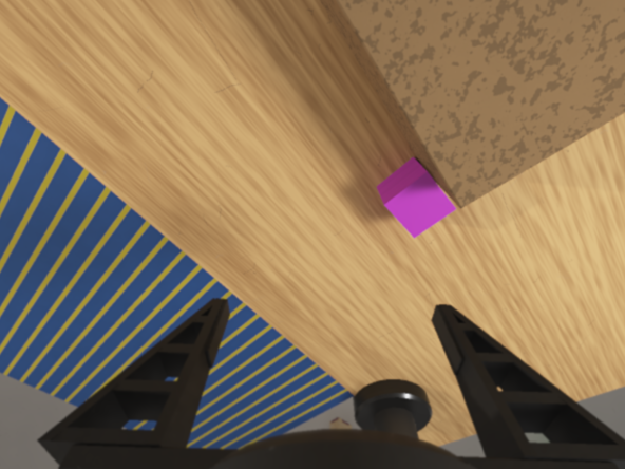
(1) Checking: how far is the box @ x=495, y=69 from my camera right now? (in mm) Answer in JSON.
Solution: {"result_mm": 135}
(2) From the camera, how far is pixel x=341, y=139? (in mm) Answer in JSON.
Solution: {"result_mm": 216}
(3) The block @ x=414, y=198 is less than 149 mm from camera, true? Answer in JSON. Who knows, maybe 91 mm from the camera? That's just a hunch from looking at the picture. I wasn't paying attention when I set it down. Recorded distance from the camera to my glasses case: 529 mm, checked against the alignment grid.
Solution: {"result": false}
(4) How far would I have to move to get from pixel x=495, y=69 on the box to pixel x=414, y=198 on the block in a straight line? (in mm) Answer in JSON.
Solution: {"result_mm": 82}
